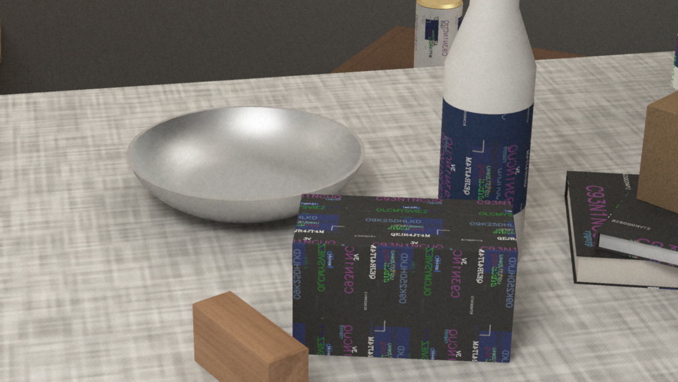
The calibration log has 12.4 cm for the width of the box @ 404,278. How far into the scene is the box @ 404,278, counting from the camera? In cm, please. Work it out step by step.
True size = 12.4 cm (as stated)
Edges: (292, 273), (515, 282)
Apparent size = sqrt((515 - 292)^2 + (282 - 273)^2) = 223 px
Focal length ≈ 1390 px
Distance from the camera = focal length * true size / apparent size = 1390 * 12.4 / 223 = 77.3 cm
